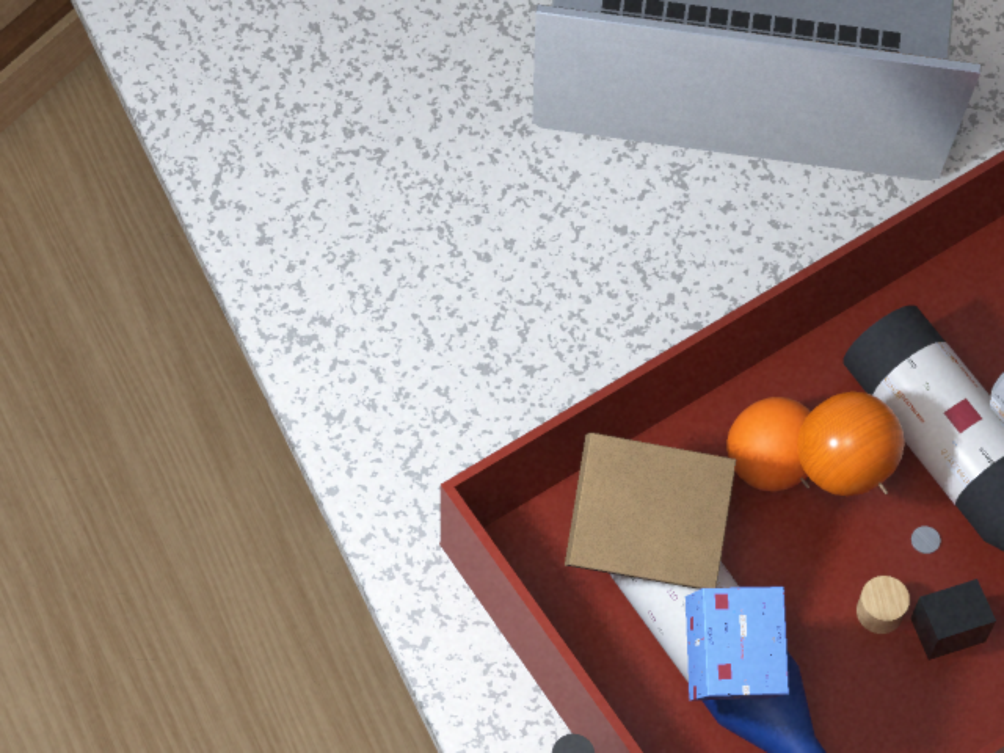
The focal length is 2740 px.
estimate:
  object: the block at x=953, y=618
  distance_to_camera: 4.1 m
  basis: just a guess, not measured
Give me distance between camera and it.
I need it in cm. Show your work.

Actual size ≈ 6.2 cm
Edge pixels: (916, 631), (989, 607)
Size in the image = √((989 - 916)² + (631 - 607)²) = 77 px
Depth = focal length · actual size / size in the image = 2740 · 6.2 / 77 = 220.6 cm
